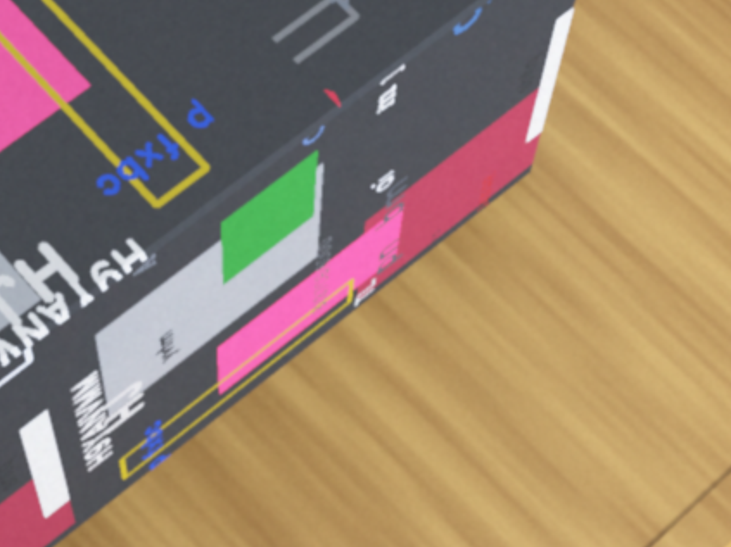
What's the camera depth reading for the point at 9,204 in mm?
263 mm.
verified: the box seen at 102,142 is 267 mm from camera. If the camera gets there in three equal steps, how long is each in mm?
89 mm.
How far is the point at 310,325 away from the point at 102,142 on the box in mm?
71 mm.
